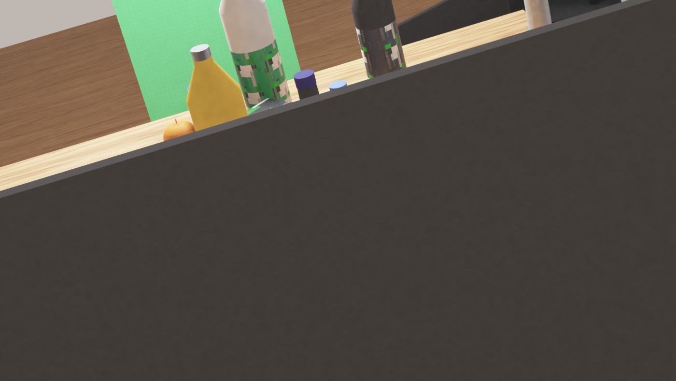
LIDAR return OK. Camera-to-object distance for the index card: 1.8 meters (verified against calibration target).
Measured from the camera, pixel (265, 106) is 2.4 meters away.
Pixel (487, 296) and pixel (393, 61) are 0.9 meters apart.
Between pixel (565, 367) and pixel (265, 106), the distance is 0.9 meters.
